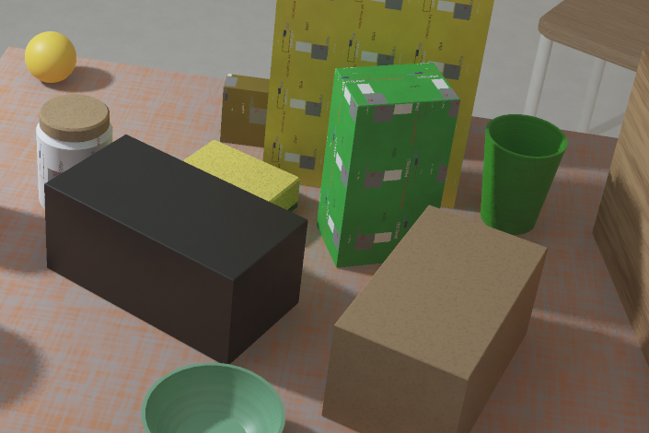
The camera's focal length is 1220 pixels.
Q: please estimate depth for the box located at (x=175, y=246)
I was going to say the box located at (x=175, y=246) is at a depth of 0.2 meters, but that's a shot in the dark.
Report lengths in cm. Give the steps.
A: Physical span ≈ 13.9 cm
Endpoints: (136, 316), (204, 172)
Span in the image = √((204 − 136)² + (316 − 172)²) = 159 px
Depth = focal length × physical span / span in the image = 1220 × 13.9 / 159 = 106.7 cm
